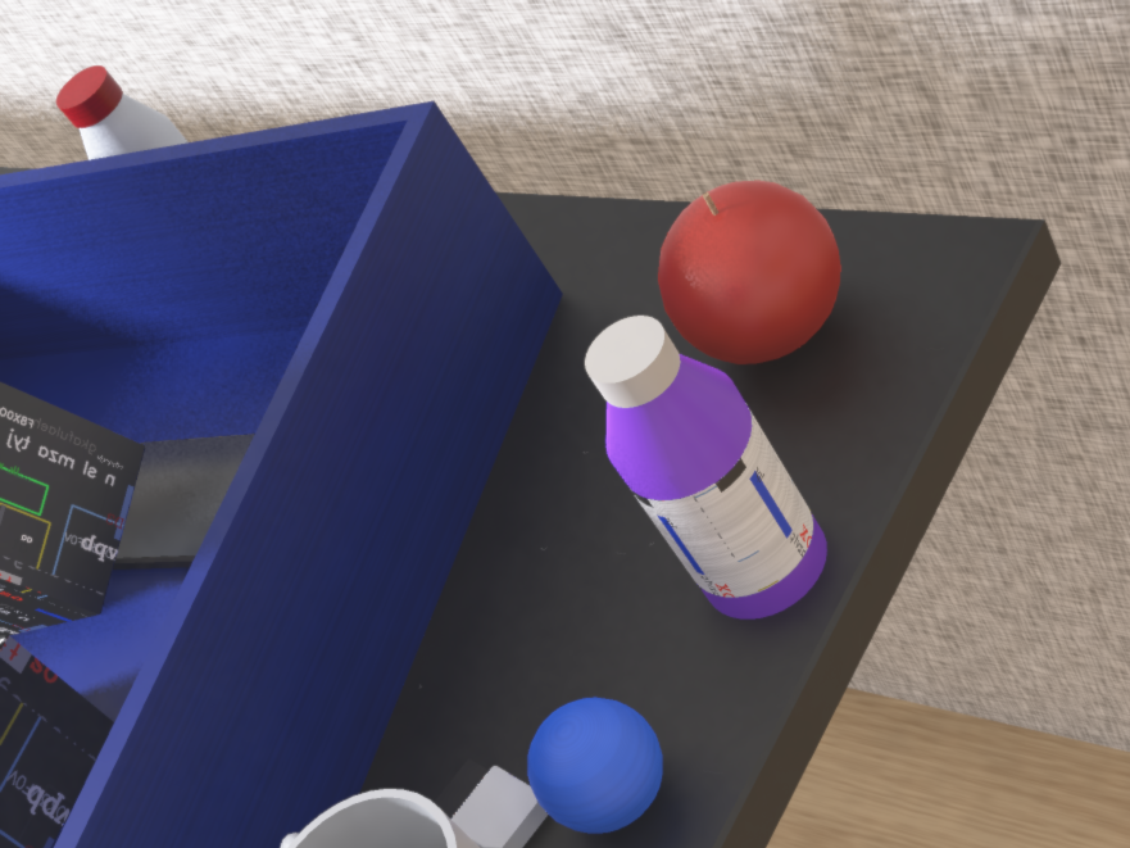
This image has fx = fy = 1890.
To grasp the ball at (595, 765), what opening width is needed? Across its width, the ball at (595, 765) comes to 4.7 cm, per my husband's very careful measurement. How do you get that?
Actual span ≈ 4.7 cm (as stated)
No estimate is needed, so the answer is 4.7 cm.
